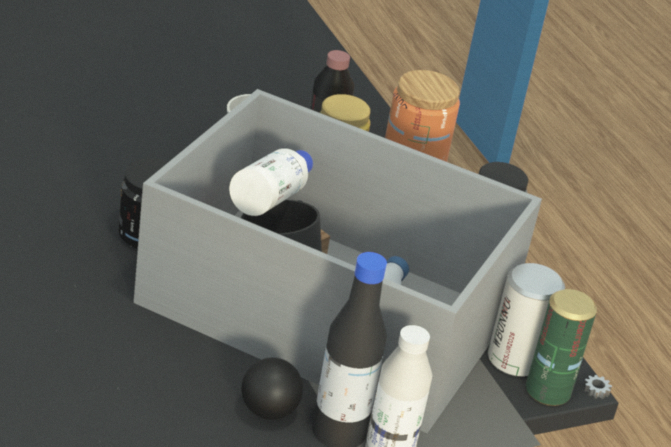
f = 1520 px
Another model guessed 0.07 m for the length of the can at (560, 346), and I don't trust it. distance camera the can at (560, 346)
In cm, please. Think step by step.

Real size ≈ 13.9 cm
Edges: (543, 404), (577, 291)
Size in pixels = √((577 - 543)² + (404 - 291)²) = 118 px
Distance from the camera = focal length × real size / size in pixels = 1520 × 13.9 / 118 = 179.1 cm
